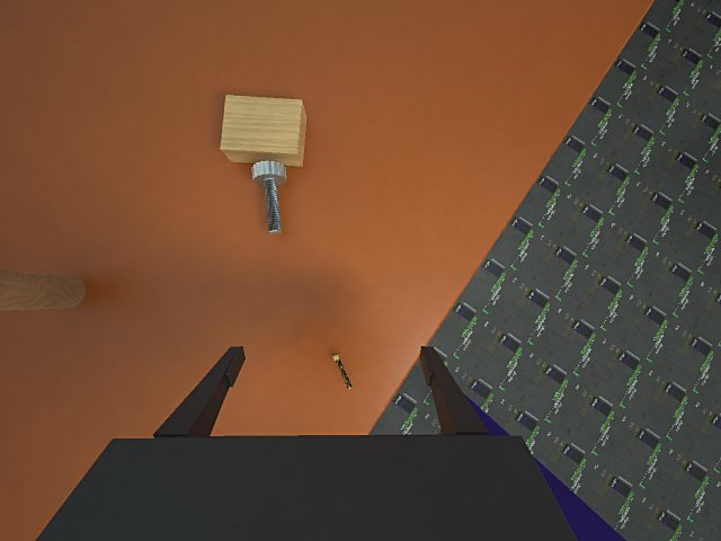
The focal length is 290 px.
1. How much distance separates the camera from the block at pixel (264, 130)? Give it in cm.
20.7 cm.
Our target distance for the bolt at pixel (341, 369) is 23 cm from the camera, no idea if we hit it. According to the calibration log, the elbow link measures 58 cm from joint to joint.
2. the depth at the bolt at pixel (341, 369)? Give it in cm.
21 cm.
